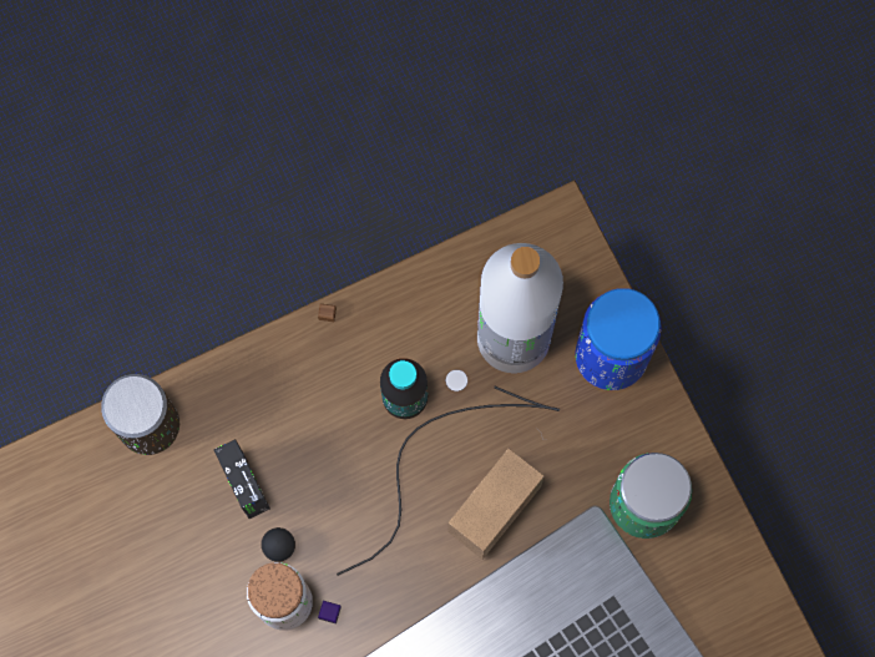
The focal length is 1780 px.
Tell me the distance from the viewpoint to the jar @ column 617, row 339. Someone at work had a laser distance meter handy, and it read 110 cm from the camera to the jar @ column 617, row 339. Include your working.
Depth: about 110.0 cm, as given
There's nothing to calculate: the depth is 110.0 cm.
